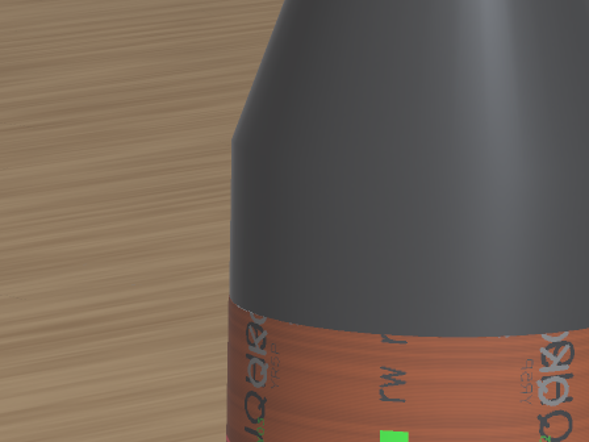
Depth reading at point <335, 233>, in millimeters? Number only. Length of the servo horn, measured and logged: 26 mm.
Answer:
889
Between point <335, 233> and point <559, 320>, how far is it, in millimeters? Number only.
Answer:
34
